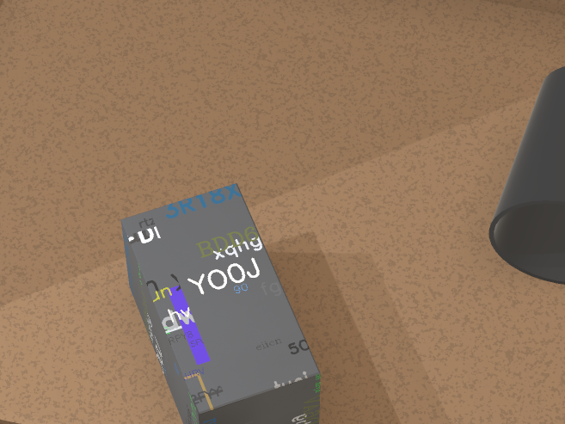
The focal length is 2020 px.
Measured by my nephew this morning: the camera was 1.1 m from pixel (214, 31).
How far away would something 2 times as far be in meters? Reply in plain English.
Going by the figure you gave, it's 2.2 meters.
